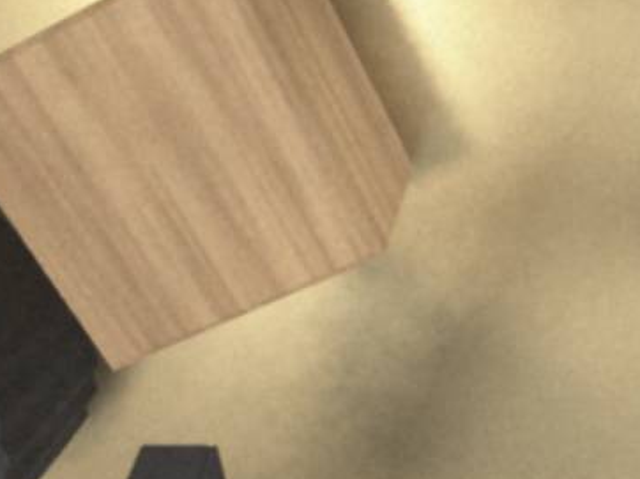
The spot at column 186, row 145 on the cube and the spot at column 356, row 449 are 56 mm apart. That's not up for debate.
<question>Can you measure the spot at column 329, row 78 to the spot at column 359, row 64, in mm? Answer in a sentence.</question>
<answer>Going straight from the spot at column 329, row 78 to the spot at column 359, row 64 covers 14 mm.</answer>
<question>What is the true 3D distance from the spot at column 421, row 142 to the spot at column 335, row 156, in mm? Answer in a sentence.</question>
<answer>A straight line from the spot at column 421, row 142 to the spot at column 335, row 156 would be 27 mm long.</answer>
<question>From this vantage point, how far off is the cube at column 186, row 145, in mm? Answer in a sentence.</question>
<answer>The cube at column 186, row 145 sits 69 mm from the camera.</answer>
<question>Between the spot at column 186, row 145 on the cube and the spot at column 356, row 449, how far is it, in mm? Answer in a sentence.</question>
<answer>Measured in 3D, the distance from the spot at column 186, row 145 on the cube to the spot at column 356, row 449 is 56 mm.</answer>
